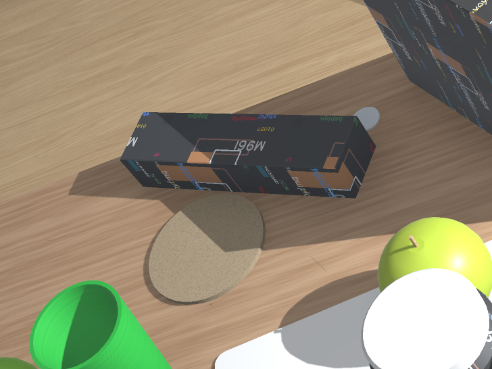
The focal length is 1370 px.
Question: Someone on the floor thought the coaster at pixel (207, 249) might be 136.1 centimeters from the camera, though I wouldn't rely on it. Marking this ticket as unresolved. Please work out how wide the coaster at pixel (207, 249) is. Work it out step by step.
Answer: Distance ≈ 101.5 cm
Opposite edges: (161, 294), (252, 203)
Size in the image = √((252 - 161)² + (294 - 203)²) = 129 px
Real size = distance · size in the image / focal length = 101.5 · 129 / 1370 = 9.6 cm
